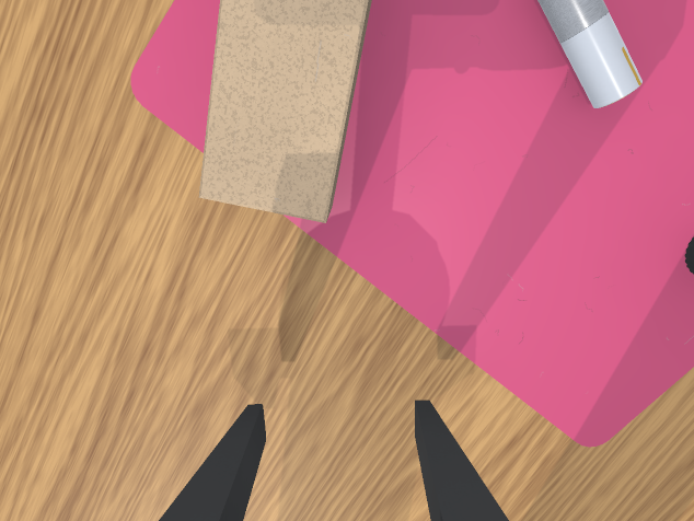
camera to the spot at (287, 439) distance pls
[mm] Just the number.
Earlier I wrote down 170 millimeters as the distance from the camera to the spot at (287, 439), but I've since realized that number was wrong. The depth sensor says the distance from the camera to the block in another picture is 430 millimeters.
188
